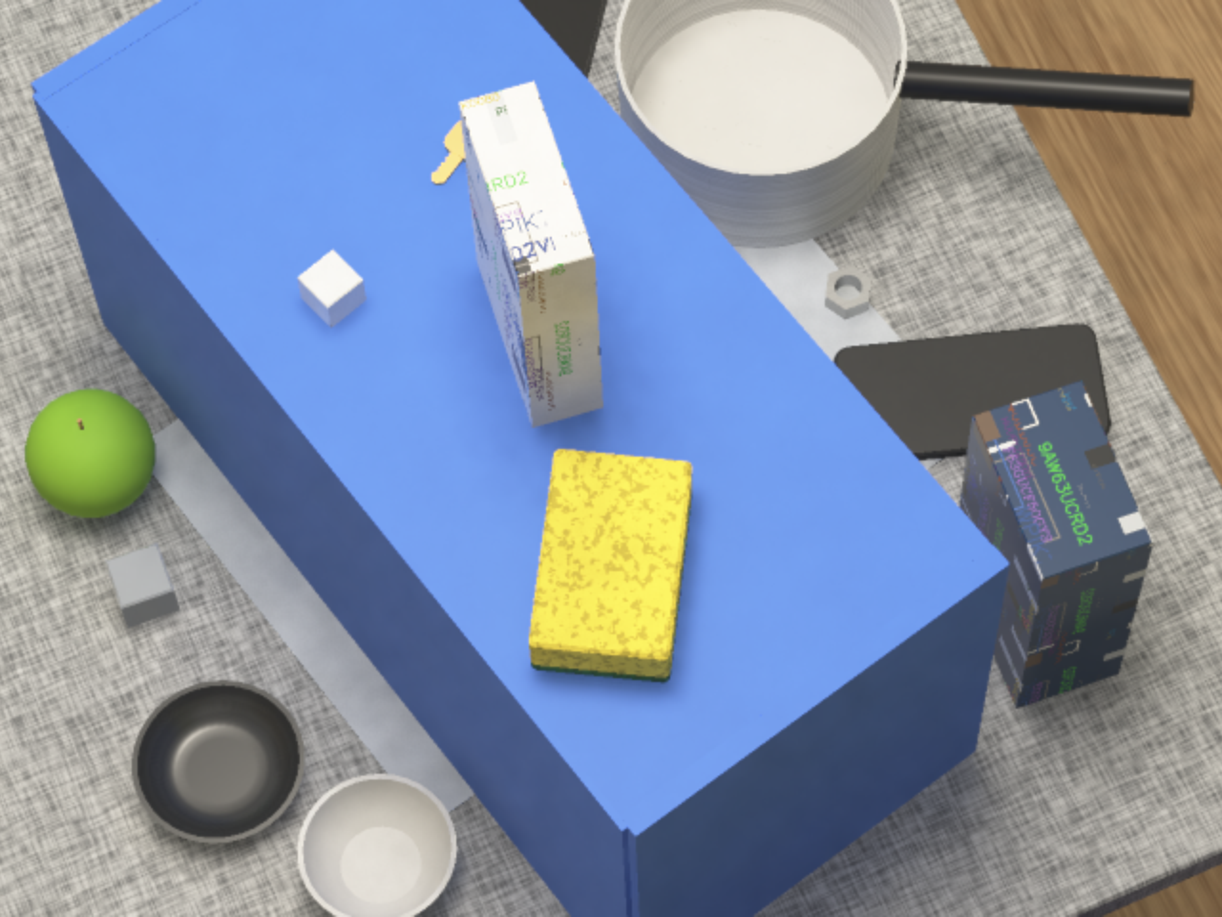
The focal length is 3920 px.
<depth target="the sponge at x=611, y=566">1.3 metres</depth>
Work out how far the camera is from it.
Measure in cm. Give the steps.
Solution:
Depth = 130.0 cm (from the question)
No estimate is needed, so the answer is 130.0 cm.
